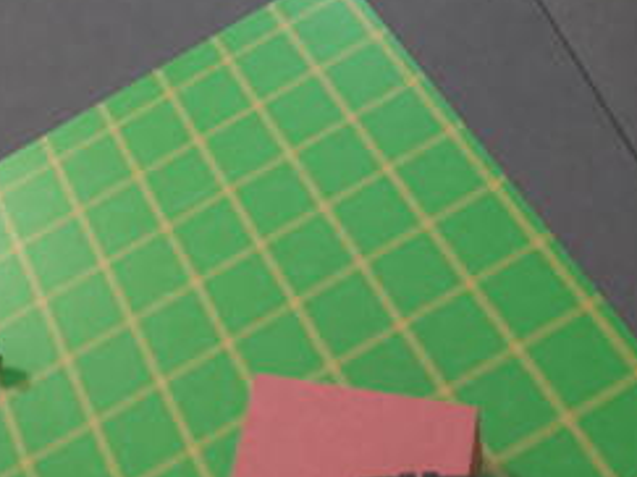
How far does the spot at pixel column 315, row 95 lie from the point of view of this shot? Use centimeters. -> 29.6
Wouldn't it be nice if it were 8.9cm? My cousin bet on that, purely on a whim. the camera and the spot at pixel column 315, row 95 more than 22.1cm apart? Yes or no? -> Yes
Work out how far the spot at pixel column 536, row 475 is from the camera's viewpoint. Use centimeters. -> 23.1
